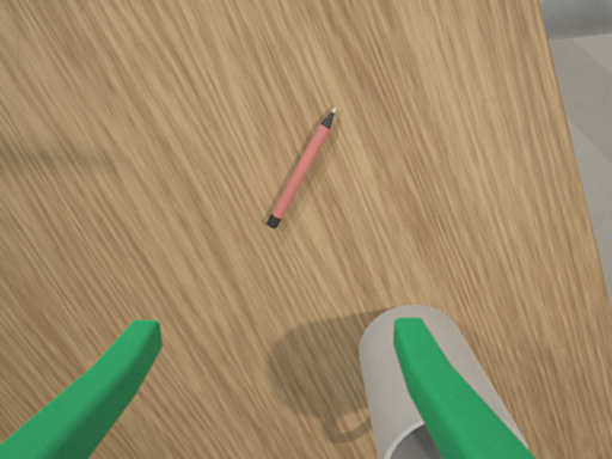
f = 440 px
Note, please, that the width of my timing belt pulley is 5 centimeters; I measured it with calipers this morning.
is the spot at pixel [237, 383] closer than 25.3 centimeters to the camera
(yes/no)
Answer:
No
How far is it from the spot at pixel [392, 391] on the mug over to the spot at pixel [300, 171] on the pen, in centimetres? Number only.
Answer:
15.3
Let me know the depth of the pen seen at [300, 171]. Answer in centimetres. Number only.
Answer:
30.3
